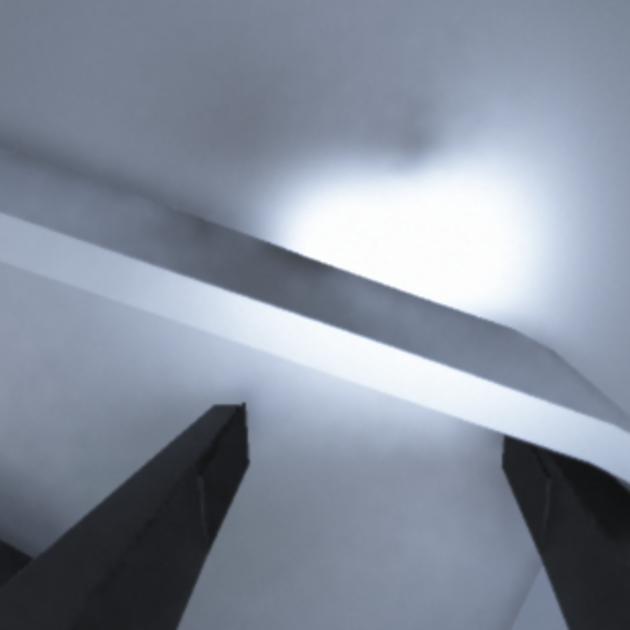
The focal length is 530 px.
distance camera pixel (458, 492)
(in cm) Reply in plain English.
The camera sees pixel (458, 492) at a depth of 14.1 centimetres.
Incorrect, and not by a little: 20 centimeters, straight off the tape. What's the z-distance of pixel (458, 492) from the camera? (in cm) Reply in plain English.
The z-distance from the camera to pixel (458, 492) is 20 centimetres.
